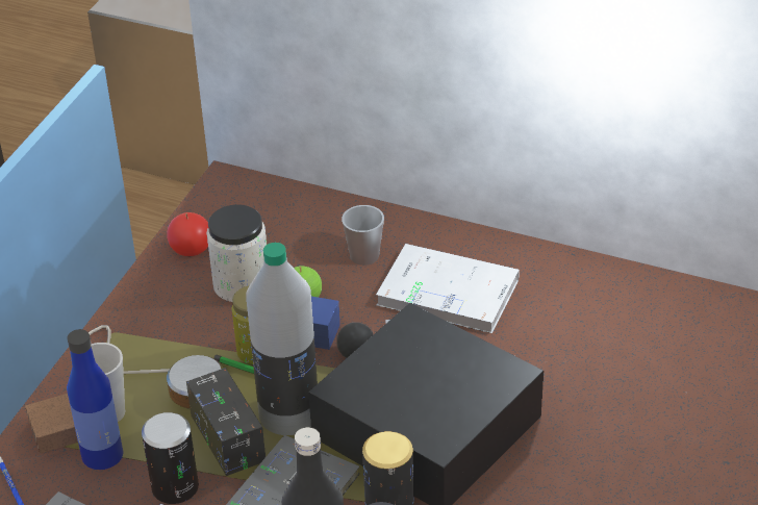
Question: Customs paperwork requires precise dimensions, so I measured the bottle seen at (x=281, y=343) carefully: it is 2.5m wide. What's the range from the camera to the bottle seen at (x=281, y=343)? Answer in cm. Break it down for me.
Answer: 2.5m can't be right, so I'll go by the picture.
Physical size: about 8.5 cm
Edge pixels: (251, 341), (313, 336)
Size in the image = sqrt((313 - 251)^2 + (341 - 336)^2) = 62 px
Focal length: about 1700 px
Distance from the camera = focal length * physical size / size in the image = 1700 * 8.5 / 62 = 233.1 cm
